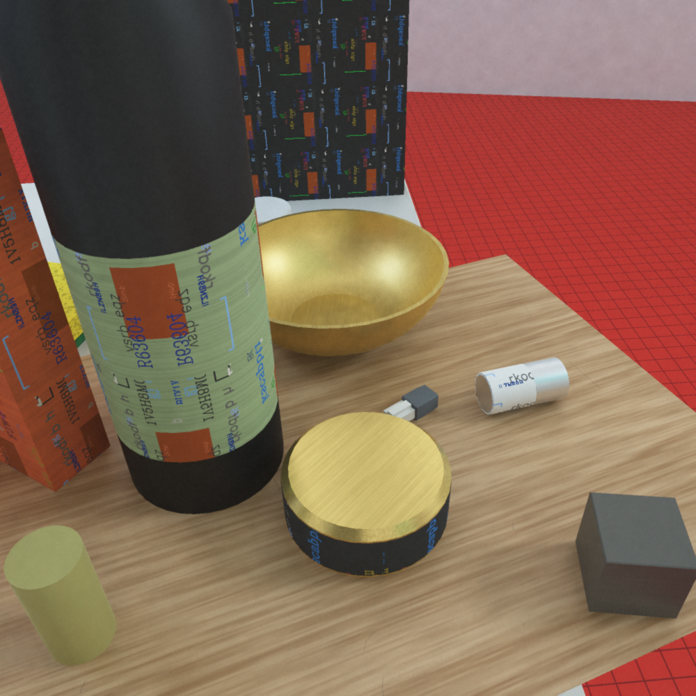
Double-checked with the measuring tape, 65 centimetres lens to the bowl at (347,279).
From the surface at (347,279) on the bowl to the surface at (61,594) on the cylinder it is 39.7 centimetres.
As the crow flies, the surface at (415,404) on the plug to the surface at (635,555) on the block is 19 centimetres.
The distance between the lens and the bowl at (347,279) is 65 centimetres.
